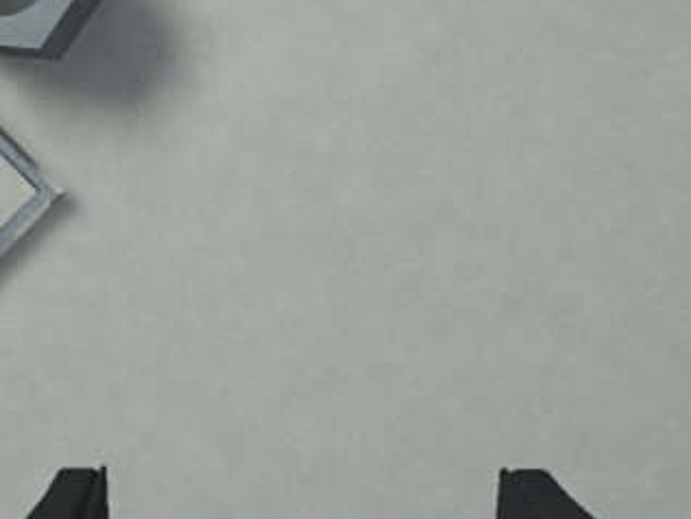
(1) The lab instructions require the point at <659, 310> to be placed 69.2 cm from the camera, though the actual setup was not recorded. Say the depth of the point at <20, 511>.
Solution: around 23.1 cm
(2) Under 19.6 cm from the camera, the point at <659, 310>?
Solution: nope
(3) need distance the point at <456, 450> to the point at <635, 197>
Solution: around 8.2 cm
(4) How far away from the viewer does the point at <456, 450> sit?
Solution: around 24 cm
